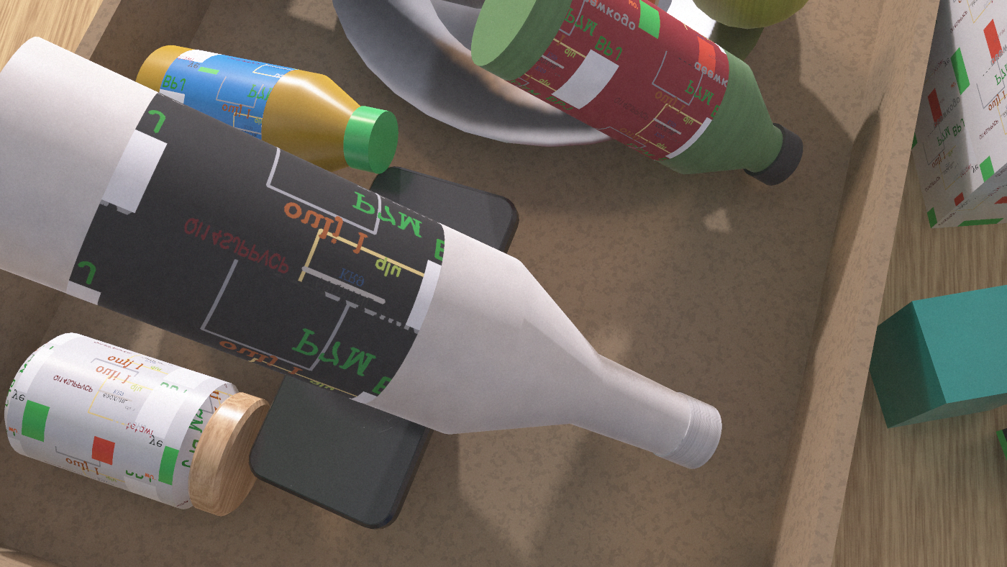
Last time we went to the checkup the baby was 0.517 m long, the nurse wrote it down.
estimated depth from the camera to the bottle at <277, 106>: 0.409 m.
